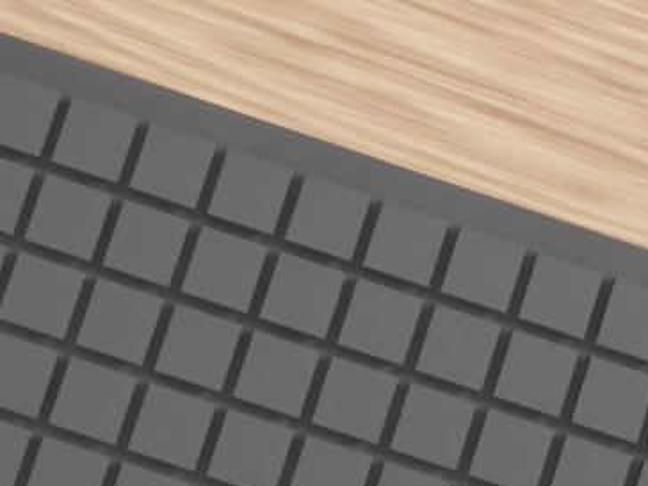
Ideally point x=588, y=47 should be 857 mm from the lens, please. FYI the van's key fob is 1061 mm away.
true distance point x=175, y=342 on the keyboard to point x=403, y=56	90 mm.
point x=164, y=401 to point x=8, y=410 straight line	36 mm.
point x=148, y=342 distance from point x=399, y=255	61 mm.
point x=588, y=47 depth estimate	468 mm.
